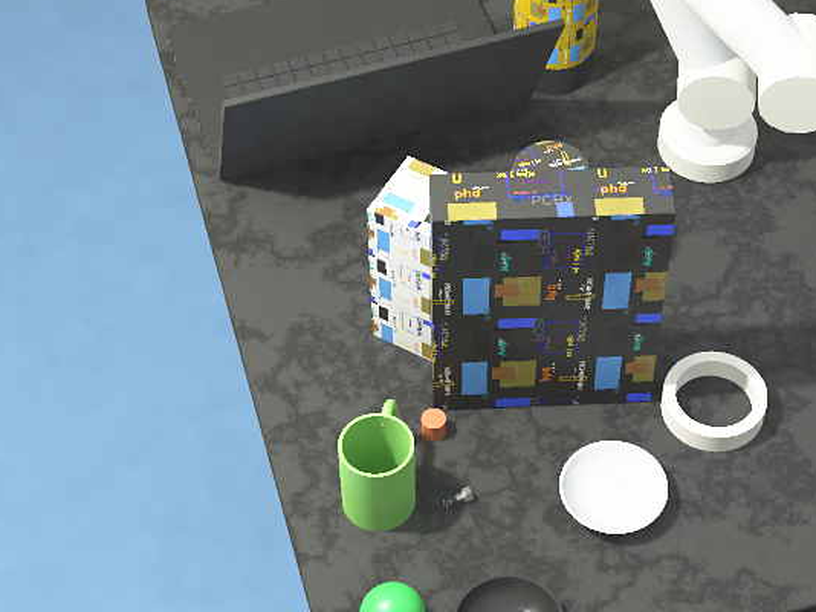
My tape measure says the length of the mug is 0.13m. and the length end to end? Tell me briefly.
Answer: The true length of the mug, not its pixel size, is 0.13m.
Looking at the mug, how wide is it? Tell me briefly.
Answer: The physical width of the mug comes out to 0.08m.
